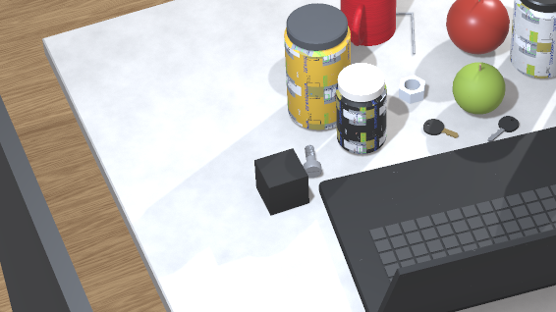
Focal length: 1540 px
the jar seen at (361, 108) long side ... 0.4 ft
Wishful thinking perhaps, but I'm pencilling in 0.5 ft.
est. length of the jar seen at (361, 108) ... 0.4 ft
